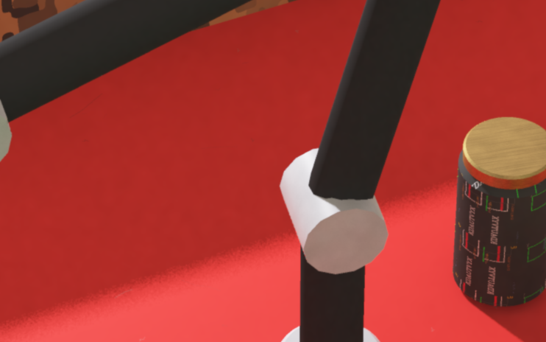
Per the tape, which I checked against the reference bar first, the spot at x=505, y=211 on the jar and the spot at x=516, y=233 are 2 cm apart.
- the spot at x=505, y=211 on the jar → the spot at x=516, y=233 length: 2 cm
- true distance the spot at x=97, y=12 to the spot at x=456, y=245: 44 cm
